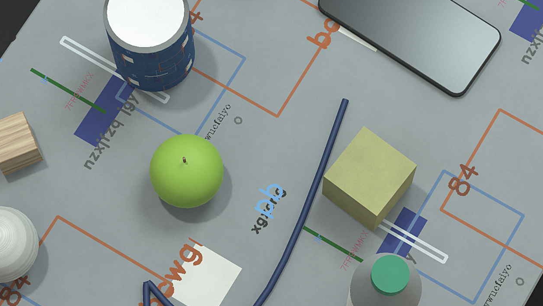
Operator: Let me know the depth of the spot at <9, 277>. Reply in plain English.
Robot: That's 1.39 m.
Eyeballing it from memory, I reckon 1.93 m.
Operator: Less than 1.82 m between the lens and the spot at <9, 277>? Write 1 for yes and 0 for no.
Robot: 1
